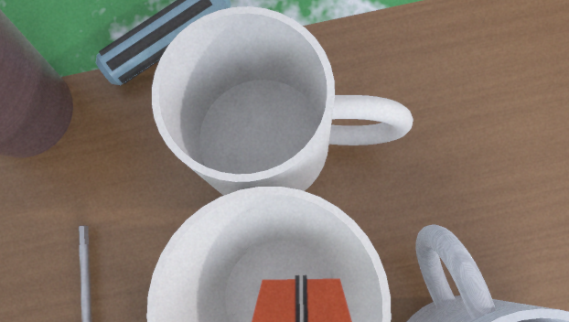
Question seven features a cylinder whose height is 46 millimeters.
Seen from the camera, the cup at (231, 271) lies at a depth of 259 millimeters.
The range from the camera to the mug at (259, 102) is 278 millimeters.
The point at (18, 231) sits 274 millimeters from the camera.
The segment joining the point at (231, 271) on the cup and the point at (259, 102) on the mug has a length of 91 millimeters.
